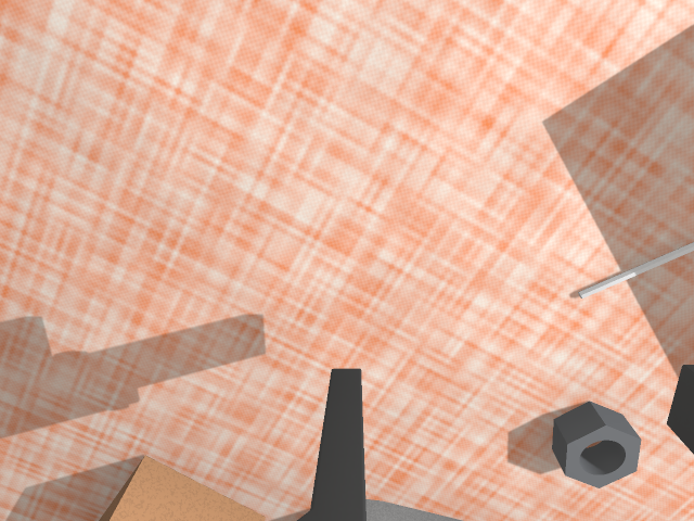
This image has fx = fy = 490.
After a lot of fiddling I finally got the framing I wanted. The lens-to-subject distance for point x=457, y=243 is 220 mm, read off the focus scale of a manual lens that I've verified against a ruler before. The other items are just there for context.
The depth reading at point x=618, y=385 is 246 mm.
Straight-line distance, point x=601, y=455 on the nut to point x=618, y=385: 39 mm.
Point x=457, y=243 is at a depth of 220 mm.
